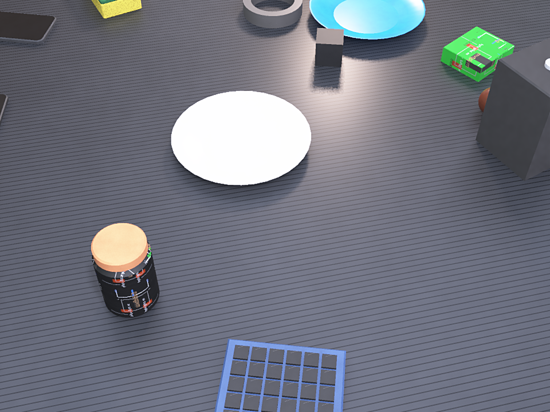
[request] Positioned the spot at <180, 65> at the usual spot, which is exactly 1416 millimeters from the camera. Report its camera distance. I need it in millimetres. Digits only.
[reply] 1416
